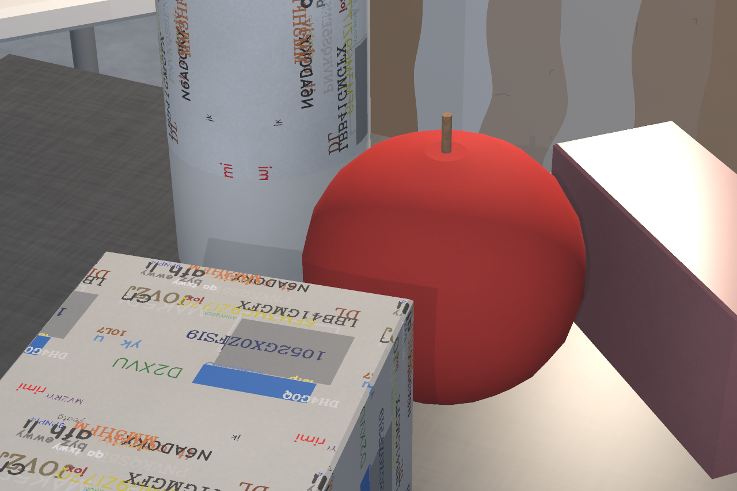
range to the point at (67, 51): 2.251 m
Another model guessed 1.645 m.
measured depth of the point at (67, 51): 2.251 m
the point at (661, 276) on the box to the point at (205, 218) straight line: 0.135 m
